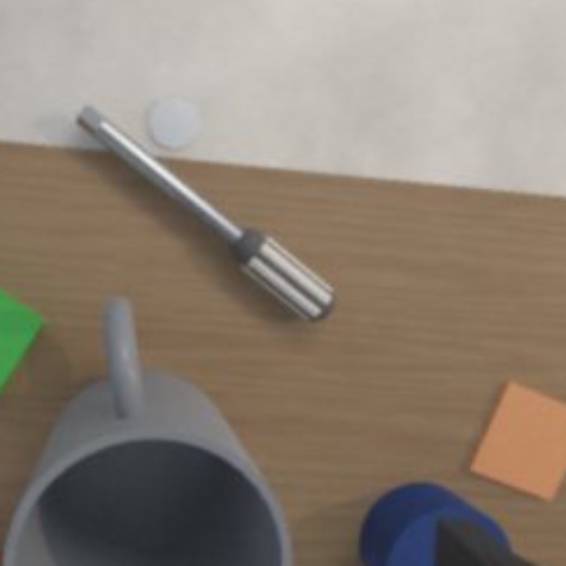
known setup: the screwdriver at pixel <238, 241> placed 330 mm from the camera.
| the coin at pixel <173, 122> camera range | 336 mm |
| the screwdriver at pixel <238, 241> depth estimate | 330 mm |
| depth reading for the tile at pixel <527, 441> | 400 mm |
